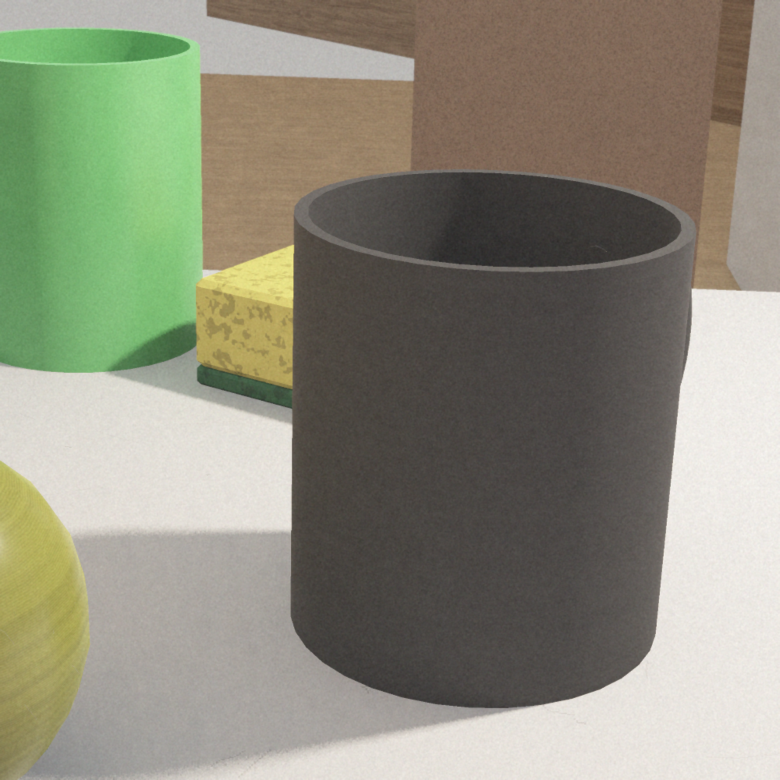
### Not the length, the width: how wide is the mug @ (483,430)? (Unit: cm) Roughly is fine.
The width across the mug @ (483,430) works out to 8 cm.

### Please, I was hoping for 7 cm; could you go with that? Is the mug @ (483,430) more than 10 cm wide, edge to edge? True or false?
False

